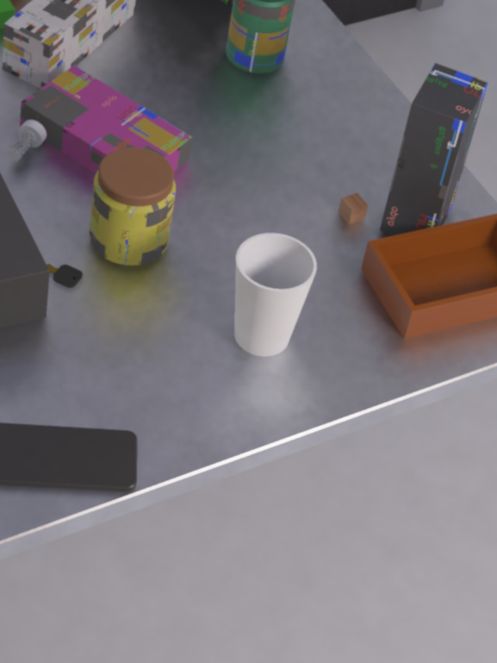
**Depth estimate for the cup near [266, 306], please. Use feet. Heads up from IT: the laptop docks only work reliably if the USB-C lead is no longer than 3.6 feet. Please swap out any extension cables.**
6.4 feet

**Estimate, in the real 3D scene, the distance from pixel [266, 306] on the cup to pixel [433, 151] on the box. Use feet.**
0.9 feet

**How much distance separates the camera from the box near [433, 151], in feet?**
6.8 feet

